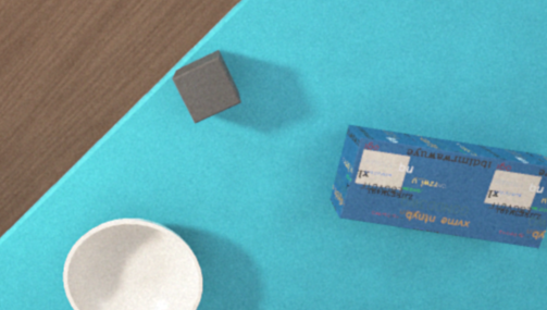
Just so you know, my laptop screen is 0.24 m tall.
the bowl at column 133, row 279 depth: 0.411 m.
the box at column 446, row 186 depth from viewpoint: 0.377 m.
